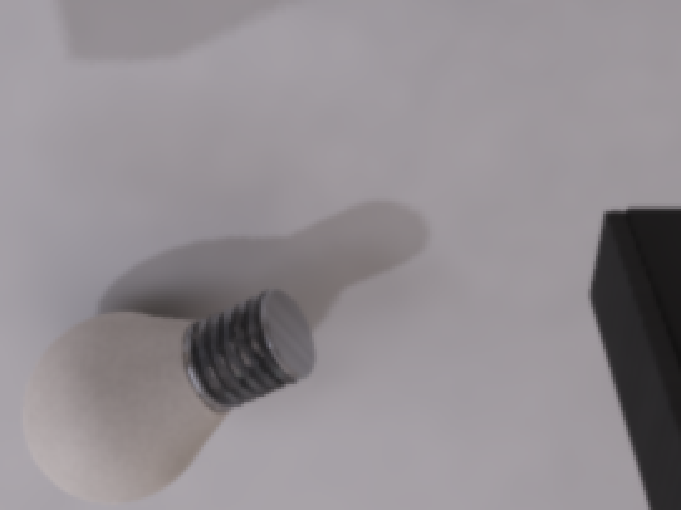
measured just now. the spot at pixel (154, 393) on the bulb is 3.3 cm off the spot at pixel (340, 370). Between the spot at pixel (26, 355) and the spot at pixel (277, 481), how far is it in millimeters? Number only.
45
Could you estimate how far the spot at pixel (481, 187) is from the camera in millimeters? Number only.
120
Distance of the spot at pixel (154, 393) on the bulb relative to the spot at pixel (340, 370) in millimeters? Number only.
33
